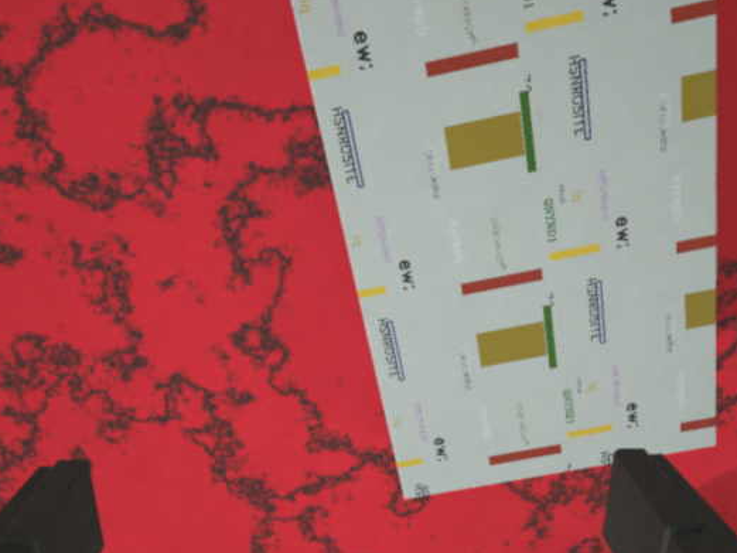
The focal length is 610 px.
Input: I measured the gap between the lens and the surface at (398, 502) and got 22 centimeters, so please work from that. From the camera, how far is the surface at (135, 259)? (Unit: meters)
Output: 0.186 m from the camera.
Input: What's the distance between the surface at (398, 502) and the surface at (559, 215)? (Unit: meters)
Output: 0.124 m
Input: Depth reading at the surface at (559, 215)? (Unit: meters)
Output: 0.153 m from the camera.
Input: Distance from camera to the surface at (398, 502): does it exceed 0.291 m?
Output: no
